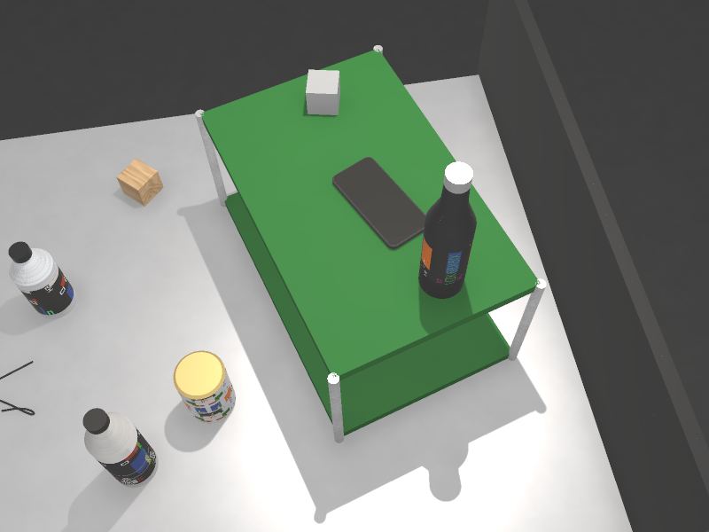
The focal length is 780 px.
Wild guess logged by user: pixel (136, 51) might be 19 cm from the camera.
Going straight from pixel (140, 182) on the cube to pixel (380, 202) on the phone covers 48.8 cm.
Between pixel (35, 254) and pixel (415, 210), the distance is 57.5 cm.
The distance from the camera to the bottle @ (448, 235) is 89.5 cm.
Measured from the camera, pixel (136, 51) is 267.1 cm away.
